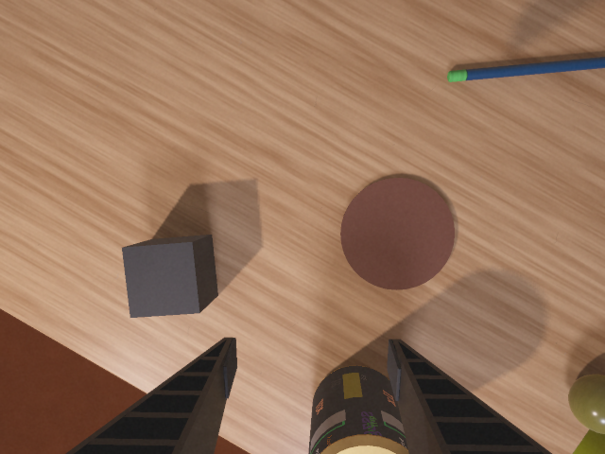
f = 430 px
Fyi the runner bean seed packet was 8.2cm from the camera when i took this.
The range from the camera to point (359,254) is 35cm.
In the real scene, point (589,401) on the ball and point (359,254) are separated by 20cm, point to point.
